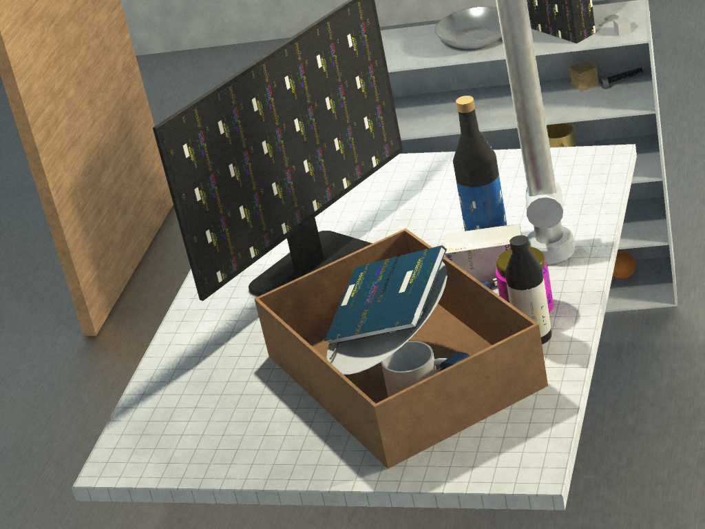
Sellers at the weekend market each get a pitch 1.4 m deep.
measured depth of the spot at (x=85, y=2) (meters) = 4.44
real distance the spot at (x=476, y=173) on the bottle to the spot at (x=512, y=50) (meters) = 0.26
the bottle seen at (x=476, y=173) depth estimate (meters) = 3.06
